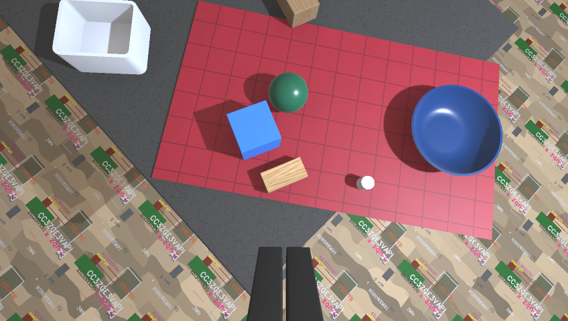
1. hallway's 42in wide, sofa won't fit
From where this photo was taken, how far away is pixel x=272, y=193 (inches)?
14.6in
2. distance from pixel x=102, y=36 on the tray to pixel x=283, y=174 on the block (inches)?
12.3in
